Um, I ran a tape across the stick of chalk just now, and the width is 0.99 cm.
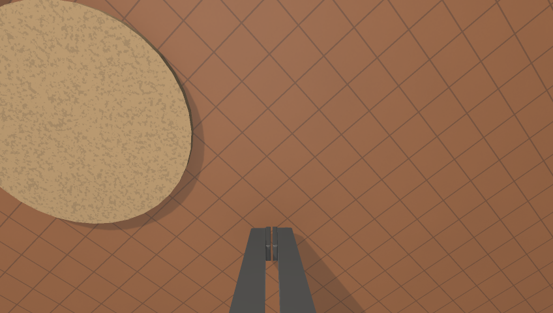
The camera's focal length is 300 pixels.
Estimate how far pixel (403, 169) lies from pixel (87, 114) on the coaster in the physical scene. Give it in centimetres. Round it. approximately 14 cm
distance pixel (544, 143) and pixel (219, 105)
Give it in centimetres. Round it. approximately 15 cm
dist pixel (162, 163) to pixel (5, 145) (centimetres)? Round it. approximately 6 cm
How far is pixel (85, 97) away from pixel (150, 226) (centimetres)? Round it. approximately 6 cm
